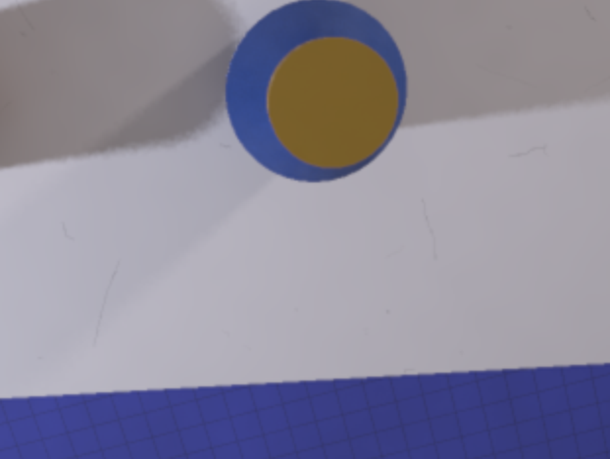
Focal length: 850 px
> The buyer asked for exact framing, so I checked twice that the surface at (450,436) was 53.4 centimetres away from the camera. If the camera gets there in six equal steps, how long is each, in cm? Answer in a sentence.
It works out to 8.9 centimetres.
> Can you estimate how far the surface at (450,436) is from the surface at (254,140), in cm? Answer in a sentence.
The distance from the surface at (254,140) to the surface at (450,436) is 28.3 centimetres.
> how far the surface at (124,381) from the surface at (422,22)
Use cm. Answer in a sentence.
The surface at (124,381) and the surface at (422,22) are 27 centimetres apart.
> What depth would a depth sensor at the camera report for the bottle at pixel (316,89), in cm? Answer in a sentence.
In camera coordinates, the bottle at pixel (316,89) has a depth of 27.8 centimetres.
